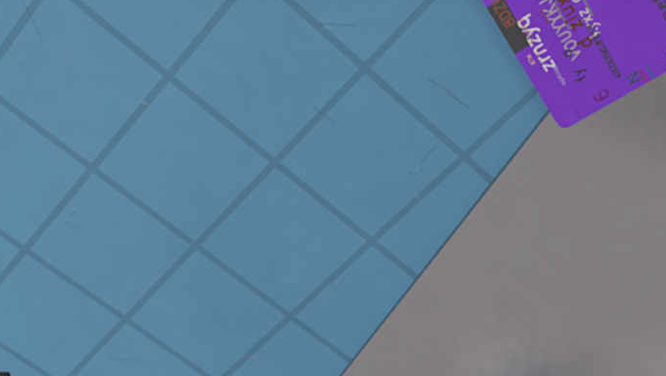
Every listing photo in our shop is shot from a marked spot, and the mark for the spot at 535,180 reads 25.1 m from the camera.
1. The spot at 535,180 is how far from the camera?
25.1 m can't be right. It looks like about 25.1 centimeters.
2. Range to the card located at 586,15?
~22.4 centimeters
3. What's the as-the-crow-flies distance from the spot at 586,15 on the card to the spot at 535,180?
~5.9 centimeters
